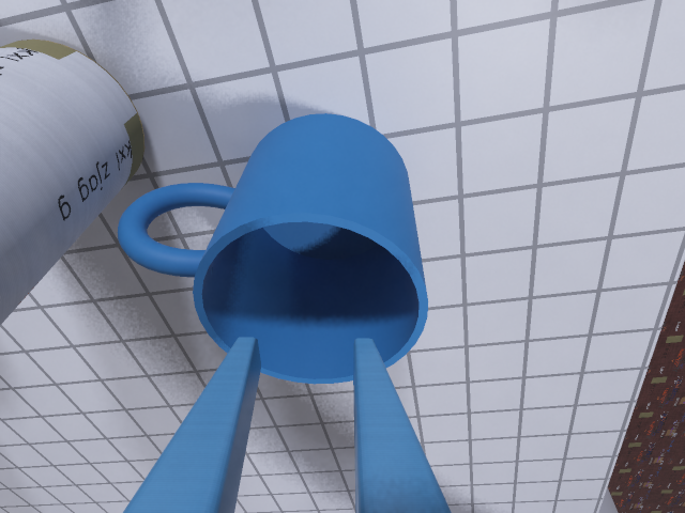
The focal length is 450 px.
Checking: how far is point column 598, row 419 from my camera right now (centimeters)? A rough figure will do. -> about 31 centimeters
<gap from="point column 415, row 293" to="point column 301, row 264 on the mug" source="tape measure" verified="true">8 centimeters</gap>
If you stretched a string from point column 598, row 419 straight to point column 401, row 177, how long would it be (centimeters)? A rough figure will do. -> about 24 centimeters
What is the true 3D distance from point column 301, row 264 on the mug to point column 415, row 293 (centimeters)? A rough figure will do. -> 8 centimeters
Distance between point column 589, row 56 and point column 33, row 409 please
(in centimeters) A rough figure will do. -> about 40 centimeters
